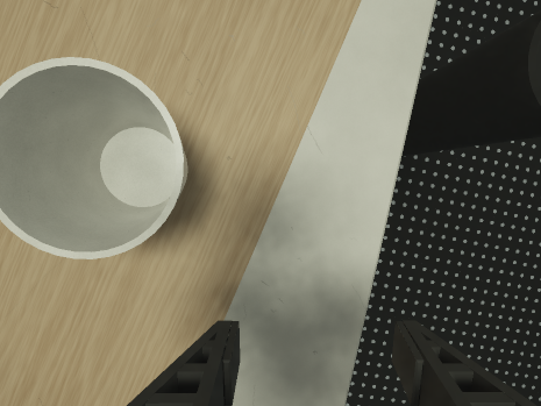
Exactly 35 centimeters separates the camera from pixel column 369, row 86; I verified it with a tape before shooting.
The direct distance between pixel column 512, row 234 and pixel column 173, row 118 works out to 163.4 centimeters.
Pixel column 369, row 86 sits 35 centimeters from the camera.
